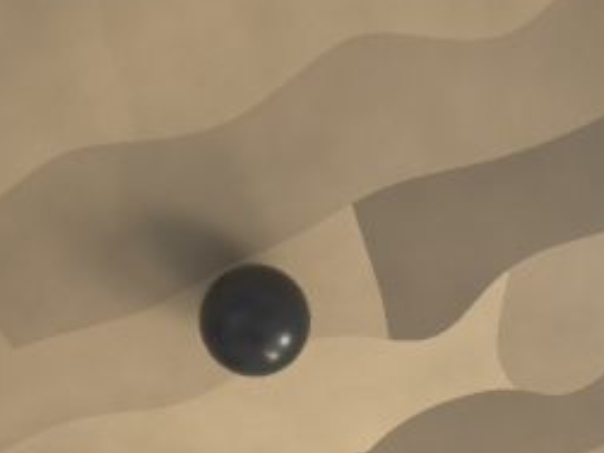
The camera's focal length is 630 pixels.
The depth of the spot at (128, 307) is 232 mm.
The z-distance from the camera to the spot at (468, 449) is 284 mm.
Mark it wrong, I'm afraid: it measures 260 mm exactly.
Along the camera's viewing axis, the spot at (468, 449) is 260 mm out.
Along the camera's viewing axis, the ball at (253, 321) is 184 mm out.
